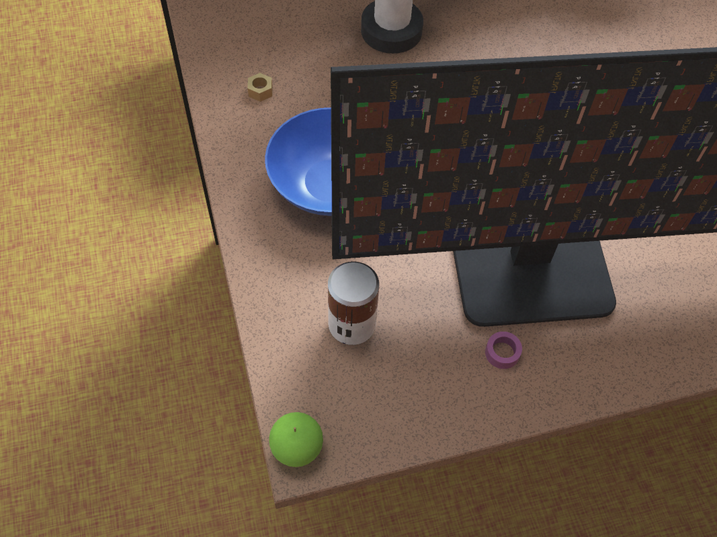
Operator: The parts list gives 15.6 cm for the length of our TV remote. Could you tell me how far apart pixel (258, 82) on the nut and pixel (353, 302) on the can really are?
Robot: In the real scene, pixel (258, 82) on the nut and pixel (353, 302) on the can are separated by 50.5 cm, point to point.
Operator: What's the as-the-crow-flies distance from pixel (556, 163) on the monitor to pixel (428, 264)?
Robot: A string stretched from pixel (556, 163) on the monitor to pixel (428, 264) would measure 29.5 cm.
